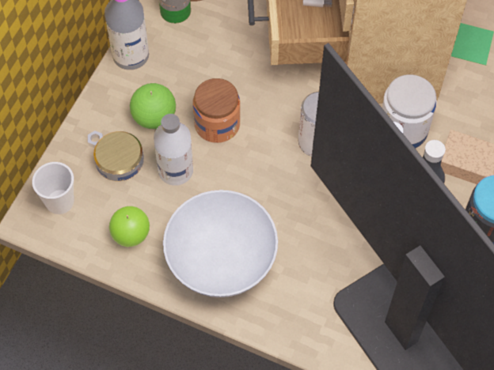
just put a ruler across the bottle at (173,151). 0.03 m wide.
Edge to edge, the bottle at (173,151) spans 0.03 m.
